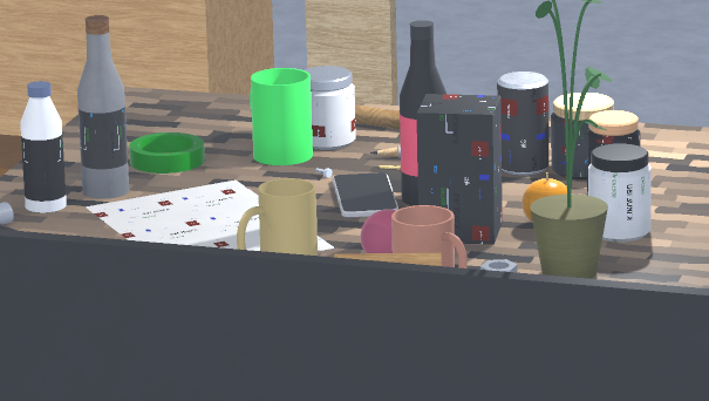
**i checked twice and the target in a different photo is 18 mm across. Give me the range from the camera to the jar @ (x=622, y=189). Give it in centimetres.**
Approximately 422cm.

